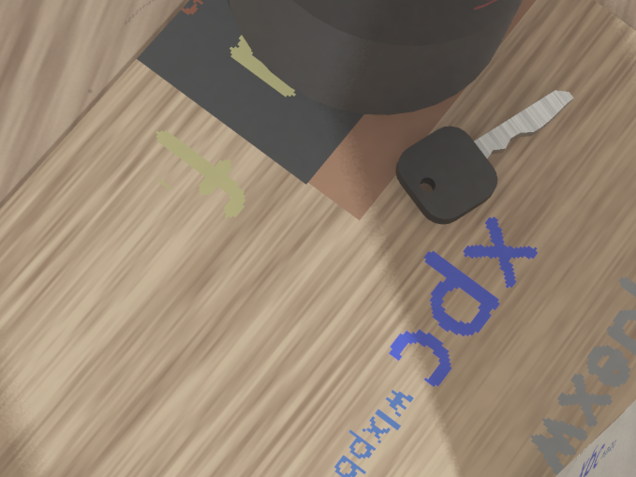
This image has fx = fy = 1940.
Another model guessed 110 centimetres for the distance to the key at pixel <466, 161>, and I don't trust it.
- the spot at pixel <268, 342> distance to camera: 47 centimetres
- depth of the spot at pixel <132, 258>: 48 centimetres
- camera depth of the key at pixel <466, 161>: 49 centimetres
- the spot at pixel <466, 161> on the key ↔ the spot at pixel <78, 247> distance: 10 centimetres
